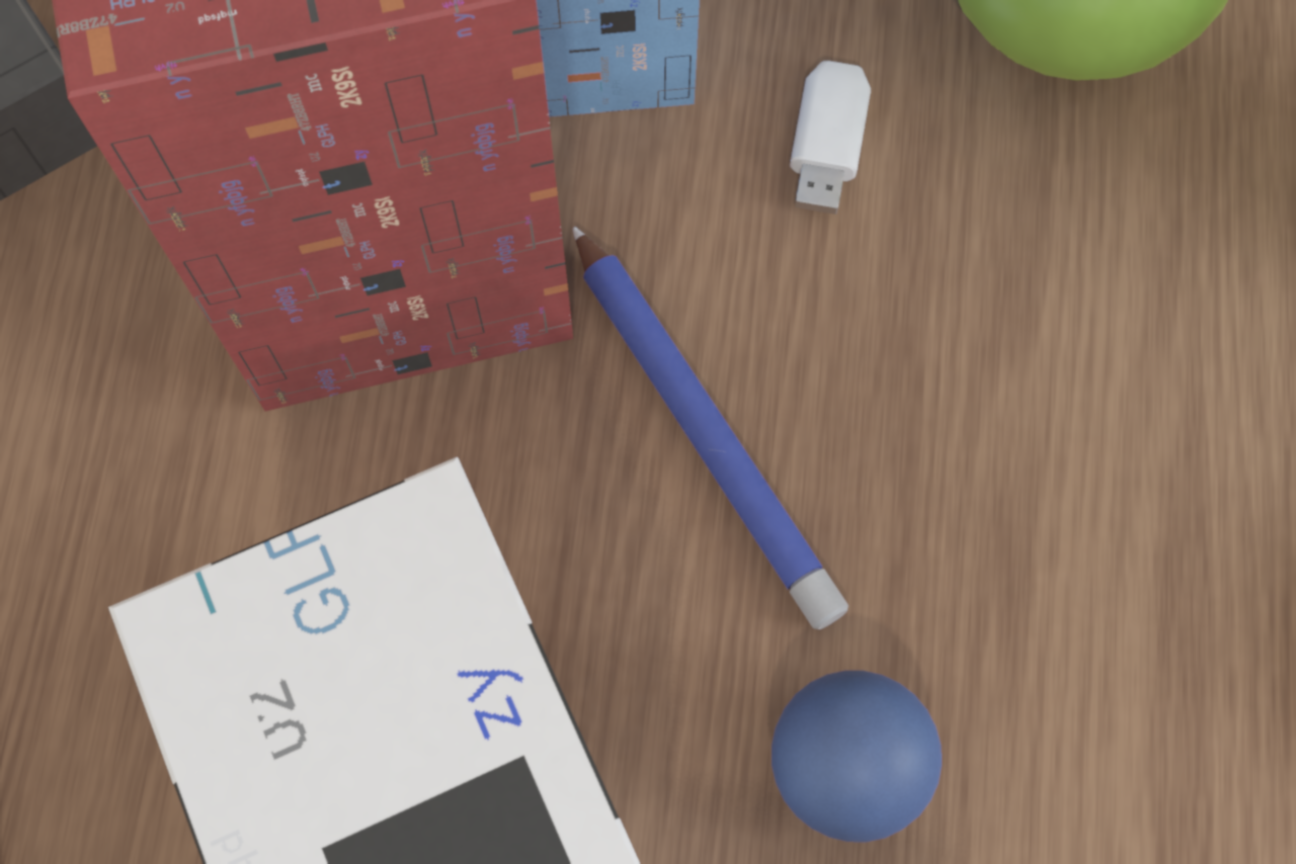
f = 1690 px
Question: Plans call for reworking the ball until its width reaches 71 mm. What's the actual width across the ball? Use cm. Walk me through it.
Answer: Distance from the camera ≈ 39.9 cm
Endpoints: (772, 756), (941, 756)
Apparent size = 941 − 772 = 169 px
Actual size = distance from the camera × apparent size ÷ focal length = 39.9 × 169 ÷ 1690 = 4.0 cm
